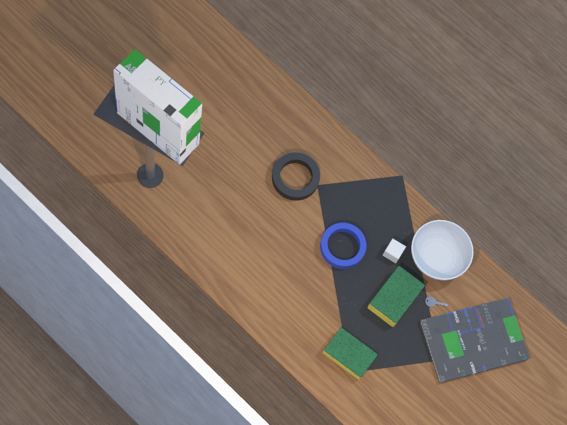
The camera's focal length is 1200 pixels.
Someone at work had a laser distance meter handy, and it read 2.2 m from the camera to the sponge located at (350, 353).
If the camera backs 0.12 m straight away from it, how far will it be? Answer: 2.32 m
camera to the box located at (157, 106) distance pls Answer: 1.9 m
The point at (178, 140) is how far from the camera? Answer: 1.95 m
